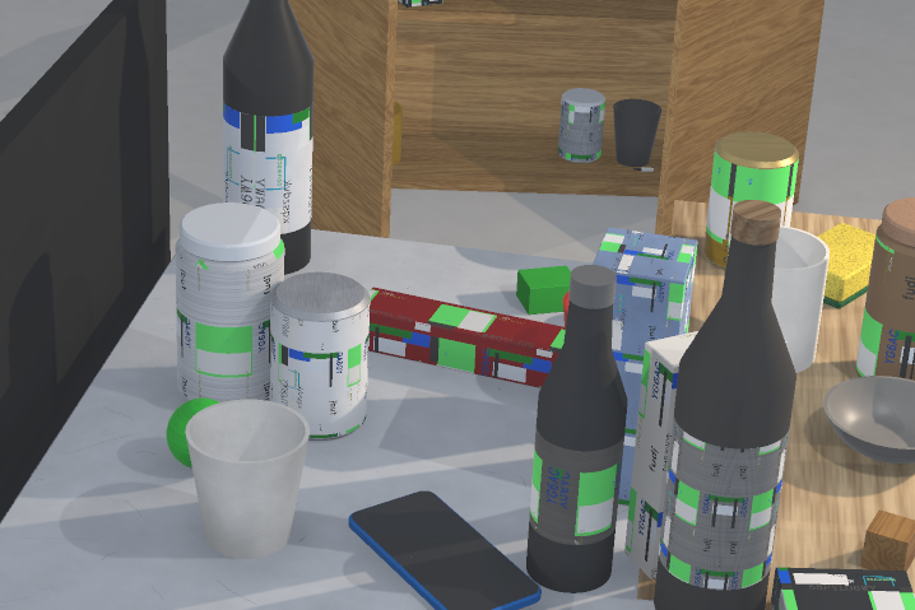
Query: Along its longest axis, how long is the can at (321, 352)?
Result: 0.13m
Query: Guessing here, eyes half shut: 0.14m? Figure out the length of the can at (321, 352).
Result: 0.13m
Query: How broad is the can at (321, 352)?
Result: 0.07m
